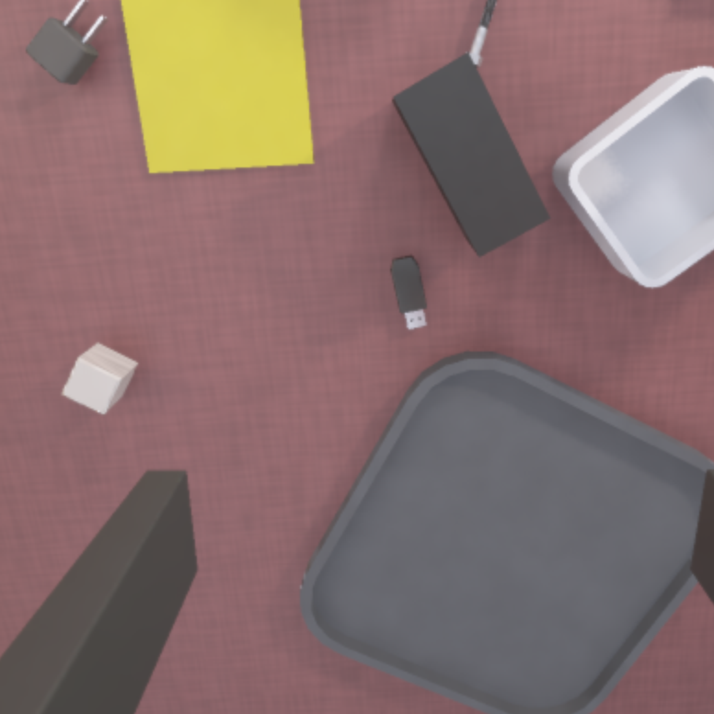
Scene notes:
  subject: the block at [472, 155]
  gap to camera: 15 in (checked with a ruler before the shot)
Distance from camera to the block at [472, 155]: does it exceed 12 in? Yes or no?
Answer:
Yes.
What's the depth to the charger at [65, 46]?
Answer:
Approximately 16 in.
